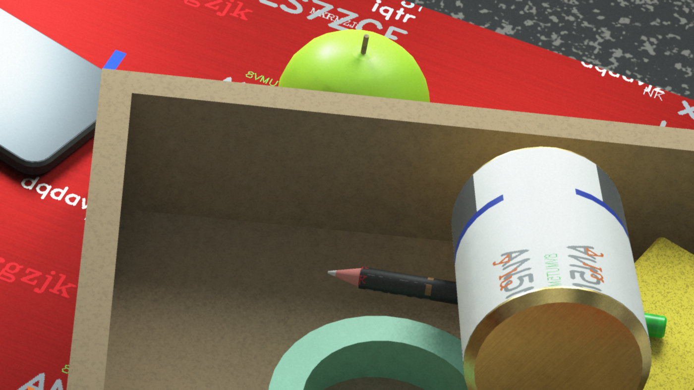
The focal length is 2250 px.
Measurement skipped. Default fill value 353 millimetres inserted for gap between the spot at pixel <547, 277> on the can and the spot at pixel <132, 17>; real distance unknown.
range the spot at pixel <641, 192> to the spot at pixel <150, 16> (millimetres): 270
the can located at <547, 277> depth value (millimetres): 870
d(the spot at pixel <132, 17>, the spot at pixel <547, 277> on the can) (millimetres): 334
